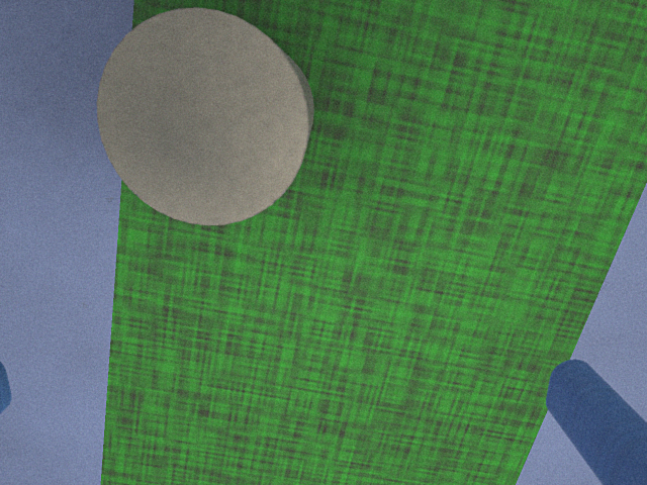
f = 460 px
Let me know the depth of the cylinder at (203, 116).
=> Around 105 mm.
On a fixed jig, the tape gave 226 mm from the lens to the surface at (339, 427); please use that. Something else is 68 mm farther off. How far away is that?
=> 294 mm.
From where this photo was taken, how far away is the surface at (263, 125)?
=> Around 106 mm.
